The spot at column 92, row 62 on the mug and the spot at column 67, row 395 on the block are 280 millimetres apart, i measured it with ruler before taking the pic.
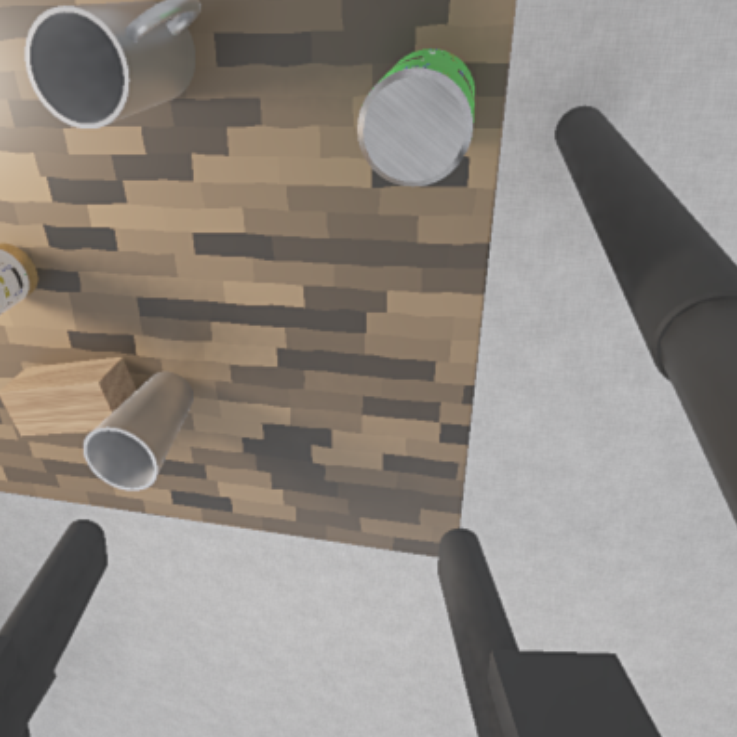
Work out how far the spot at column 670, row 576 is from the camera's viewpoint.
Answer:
1536 millimetres
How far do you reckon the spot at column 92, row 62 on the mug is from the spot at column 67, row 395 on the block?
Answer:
280 millimetres
